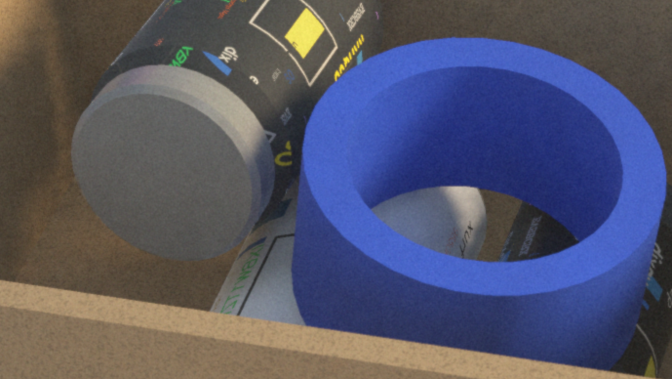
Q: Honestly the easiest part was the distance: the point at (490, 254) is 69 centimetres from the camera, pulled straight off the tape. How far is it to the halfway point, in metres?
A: 0.345 m
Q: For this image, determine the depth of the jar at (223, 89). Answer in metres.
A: 0.604 m
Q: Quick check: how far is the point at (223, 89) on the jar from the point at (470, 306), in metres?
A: 0.073 m
